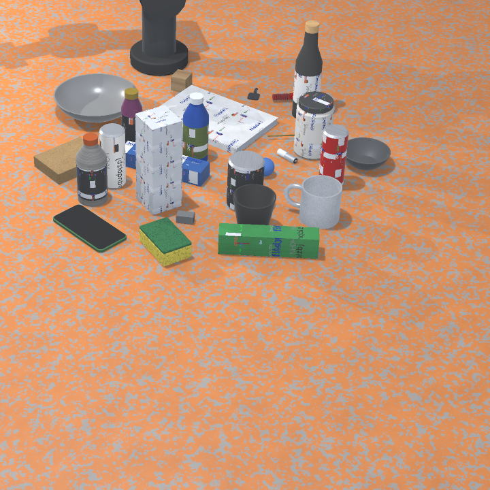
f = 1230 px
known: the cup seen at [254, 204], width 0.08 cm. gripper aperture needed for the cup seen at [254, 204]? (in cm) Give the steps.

0.08 cm can't be right, so I'll go by the picture.
Depth: about 240.5 cm
Opposite edges: (234, 203), (274, 205)
Apparent size = sqrt((274 - 234)^2 + (205 - 203)^2) = 40 px
Physical size = depth * apparent size / focal length = 240.5 * 40 / 1230 = 7.8 cm
